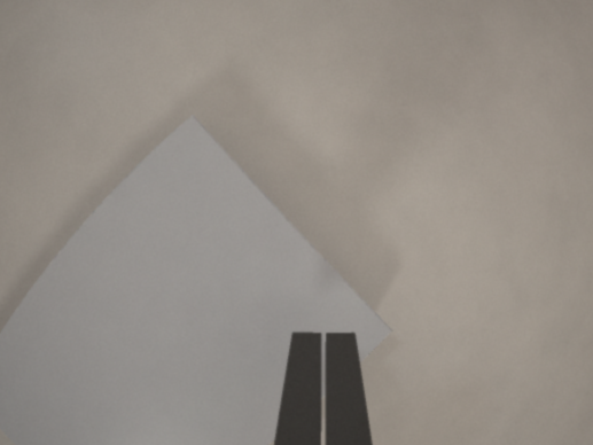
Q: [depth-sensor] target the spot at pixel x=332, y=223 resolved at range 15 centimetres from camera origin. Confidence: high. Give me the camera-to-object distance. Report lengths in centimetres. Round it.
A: 15 centimetres.
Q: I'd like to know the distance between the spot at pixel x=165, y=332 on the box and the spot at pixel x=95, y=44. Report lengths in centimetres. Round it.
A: 13 centimetres.
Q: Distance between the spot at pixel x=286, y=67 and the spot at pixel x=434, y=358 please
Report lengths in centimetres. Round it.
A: 16 centimetres.
